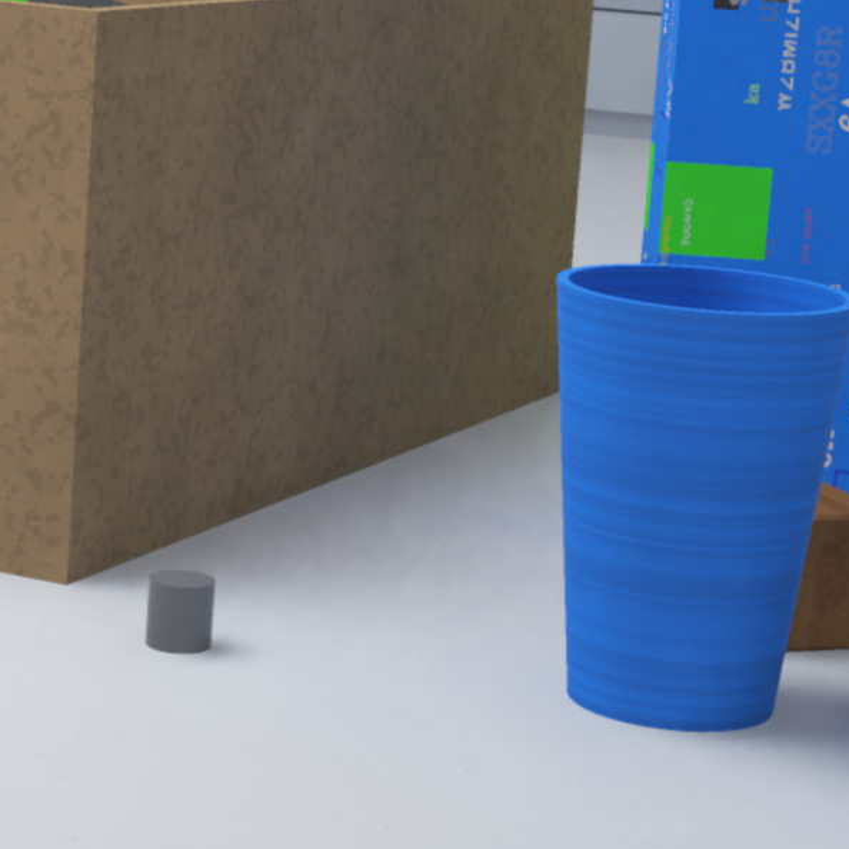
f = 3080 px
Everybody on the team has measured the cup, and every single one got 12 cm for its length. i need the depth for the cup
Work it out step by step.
Real size = 12.0 cm (as stated)
Edges: (708, 267), (708, 731)
Apparent size = 731 - 267 = 464 px
Distance = focal length · real size / apparent size = 3080 · 12.0 / 464 = 79.7 cm
